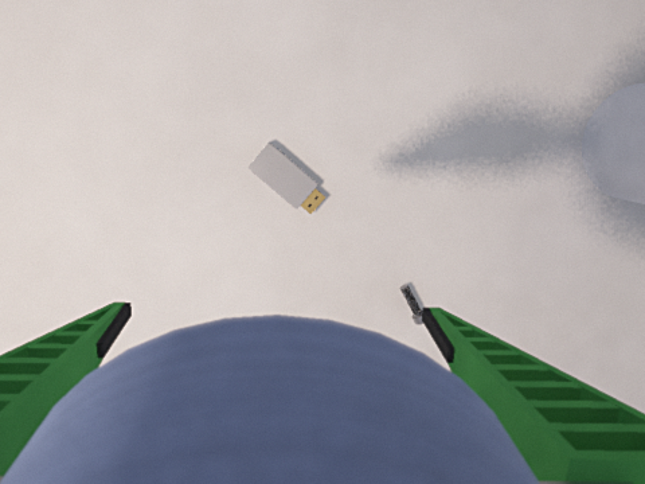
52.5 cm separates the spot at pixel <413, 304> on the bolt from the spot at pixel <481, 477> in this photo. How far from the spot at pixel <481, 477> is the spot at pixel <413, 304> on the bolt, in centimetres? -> 52.5 cm
